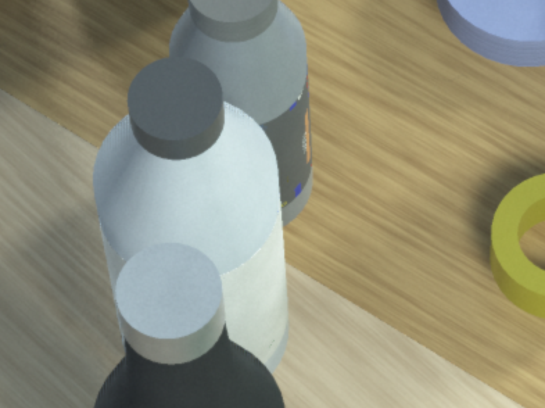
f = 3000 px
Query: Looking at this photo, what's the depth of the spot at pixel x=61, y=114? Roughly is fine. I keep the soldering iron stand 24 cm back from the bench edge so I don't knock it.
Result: Approx. 113 cm.
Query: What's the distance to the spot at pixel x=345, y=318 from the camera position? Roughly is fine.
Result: Approx. 109 cm.
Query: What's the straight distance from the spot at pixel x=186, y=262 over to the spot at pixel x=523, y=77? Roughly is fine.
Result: Approx. 32 cm.
